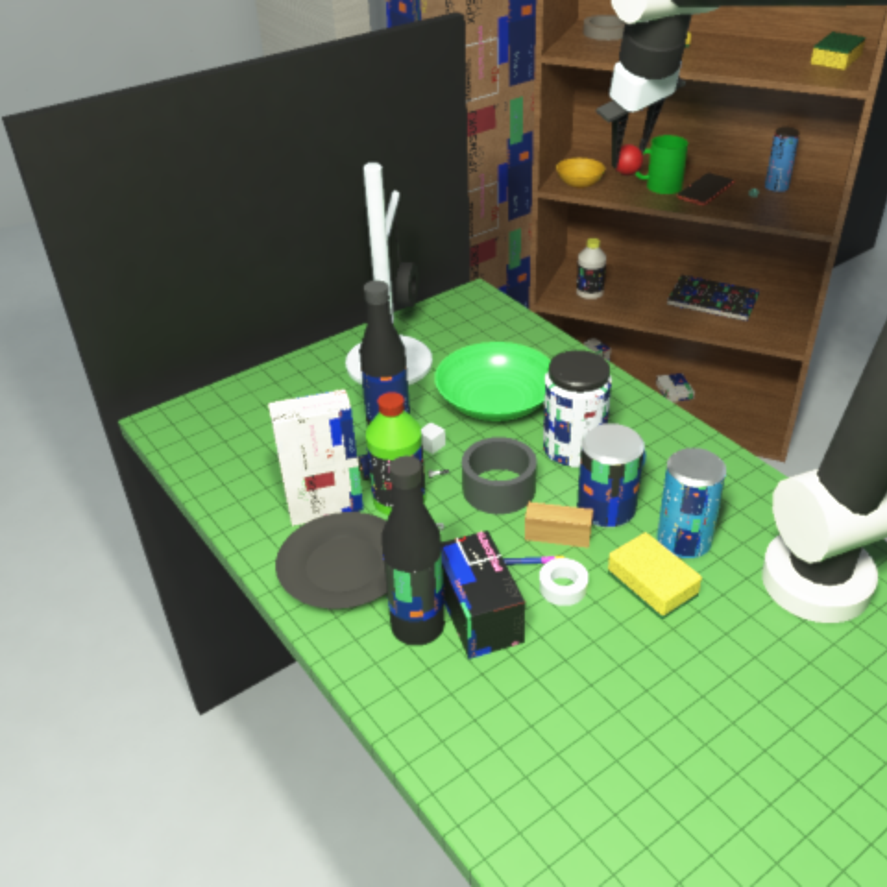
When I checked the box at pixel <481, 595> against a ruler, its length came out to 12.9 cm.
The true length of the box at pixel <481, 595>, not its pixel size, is 12.9 cm.
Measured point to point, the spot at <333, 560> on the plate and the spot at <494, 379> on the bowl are 41.1 cm apart.
